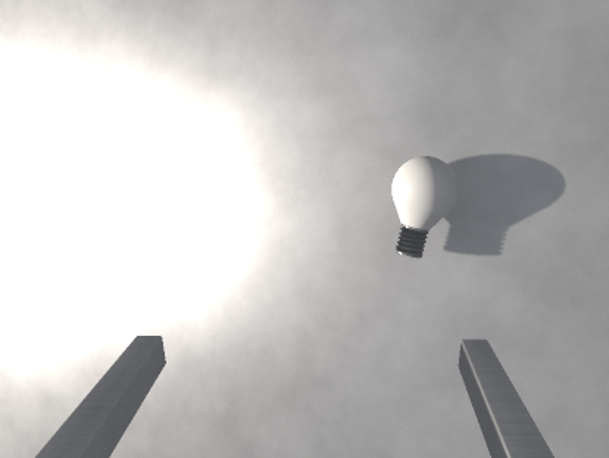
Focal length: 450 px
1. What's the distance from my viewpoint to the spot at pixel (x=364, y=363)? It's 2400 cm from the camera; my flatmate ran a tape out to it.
That 2400 cm doesn't fit this picture. I'd estimate 29.8 cm.
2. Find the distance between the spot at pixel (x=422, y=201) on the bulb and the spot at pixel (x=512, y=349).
approx. 10.6 cm
